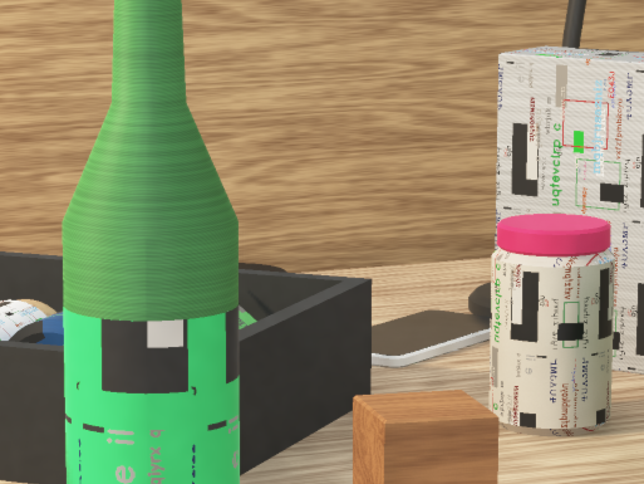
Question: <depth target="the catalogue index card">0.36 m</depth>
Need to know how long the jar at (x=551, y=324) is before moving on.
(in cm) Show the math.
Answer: Depth ≈ 154.3 cm
Edge pixels: (550, 435), (554, 214)
Size in the image = √((554 - 550)² + (435 - 214)²) = 221 px
Focal length ≈ 2680 px
Actual size = depth × size in the image / focal length = 154.3 × 221 / 2680 = 12.7 cm
